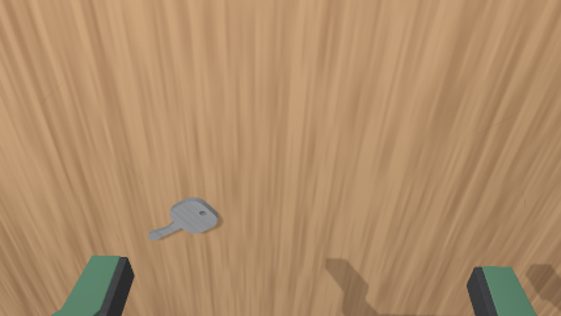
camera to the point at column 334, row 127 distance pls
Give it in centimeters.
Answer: about 21.7 cm
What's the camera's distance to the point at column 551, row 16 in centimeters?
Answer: about 17.6 cm
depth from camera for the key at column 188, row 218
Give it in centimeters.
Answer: about 26 cm
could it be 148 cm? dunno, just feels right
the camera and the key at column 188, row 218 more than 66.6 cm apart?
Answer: no
